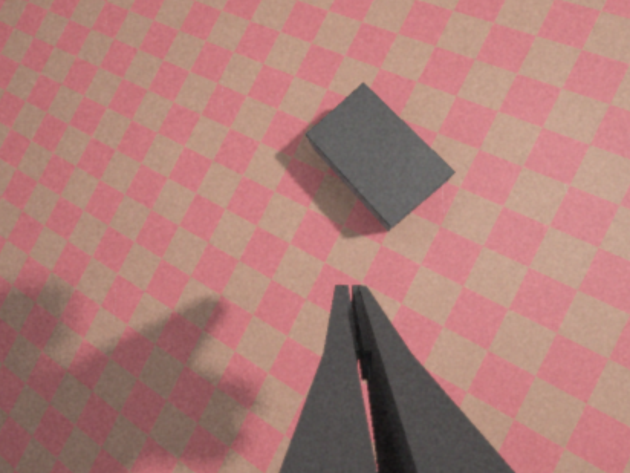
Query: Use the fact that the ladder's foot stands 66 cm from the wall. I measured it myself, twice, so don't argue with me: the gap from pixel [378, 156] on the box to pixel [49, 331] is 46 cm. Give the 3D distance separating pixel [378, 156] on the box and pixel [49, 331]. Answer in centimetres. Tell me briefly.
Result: I get 46 cm.
